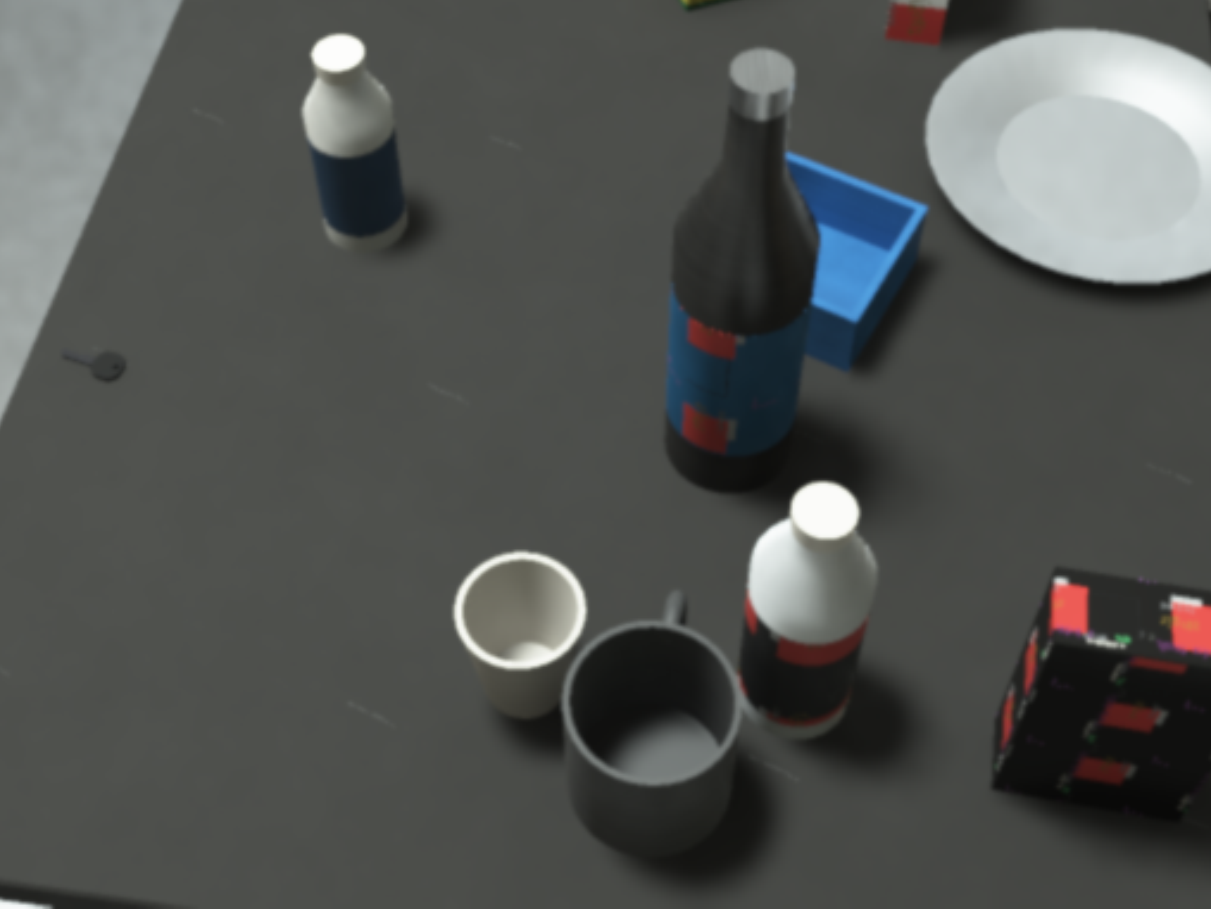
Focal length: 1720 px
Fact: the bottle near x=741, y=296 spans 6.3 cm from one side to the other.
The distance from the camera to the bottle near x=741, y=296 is 75.2 cm.
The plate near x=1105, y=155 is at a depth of 101.2 cm.
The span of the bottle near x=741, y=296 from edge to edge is 6.3 cm.
